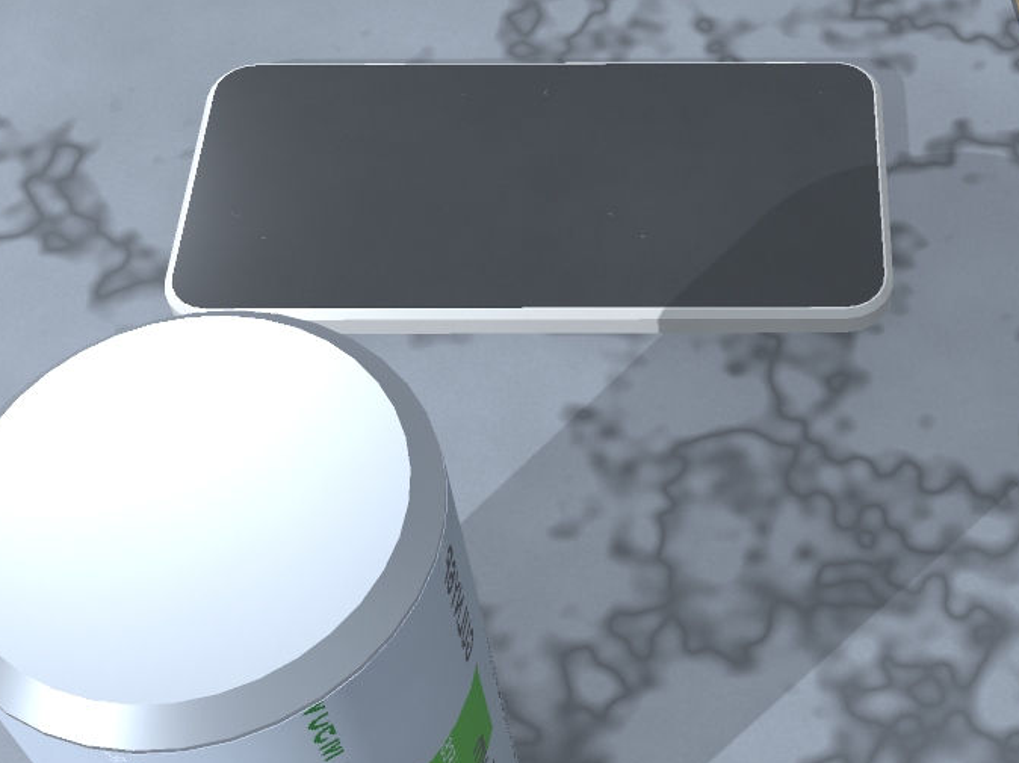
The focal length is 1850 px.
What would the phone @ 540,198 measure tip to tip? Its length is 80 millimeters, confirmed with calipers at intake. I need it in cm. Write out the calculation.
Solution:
True span ≈ 8.0 cm (your figure)
No estimate is needed, so the answer is 8.0 cm.
